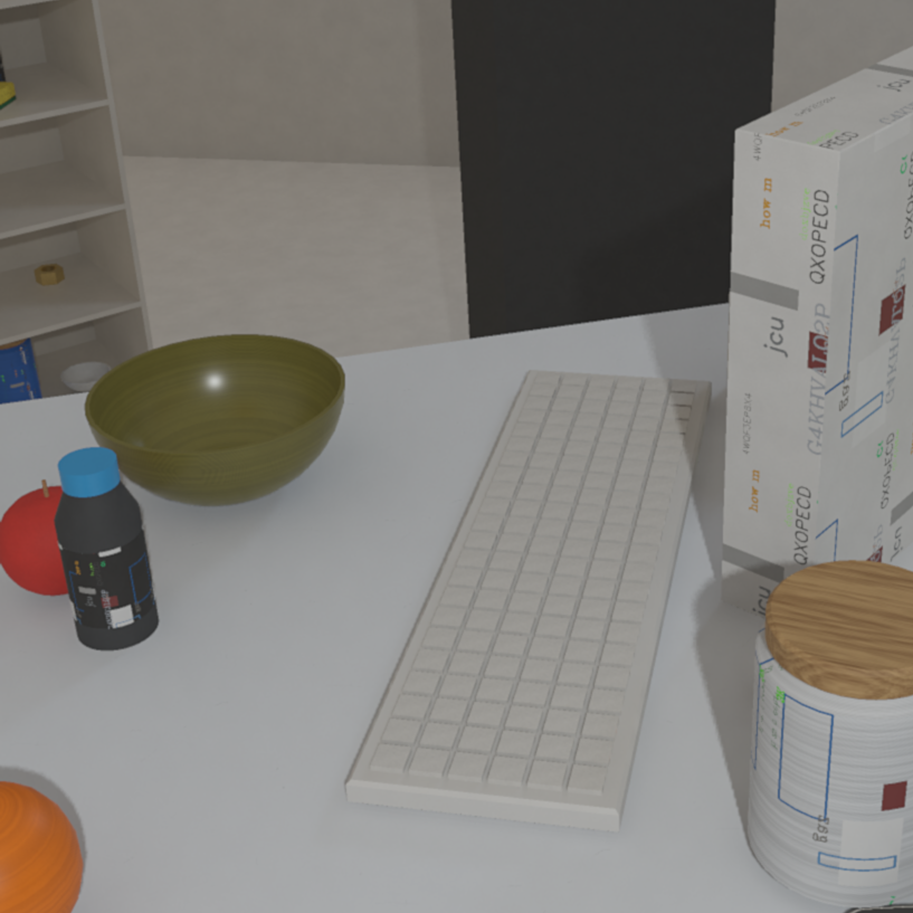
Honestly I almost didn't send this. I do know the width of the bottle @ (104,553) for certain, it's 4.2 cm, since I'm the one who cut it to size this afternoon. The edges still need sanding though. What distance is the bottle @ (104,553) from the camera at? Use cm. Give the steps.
Real size = 4.2 cm (given)
Endpoints: (60, 557), (144, 540)
Apparent size = sqrt((144 - 60)**2 + (557 - 540)**2) = 86 px
Focal length ~ 1580 px
Distance = focal length * real size / apparent size = 1580 * 4.2 / 86 = 77.2 cm
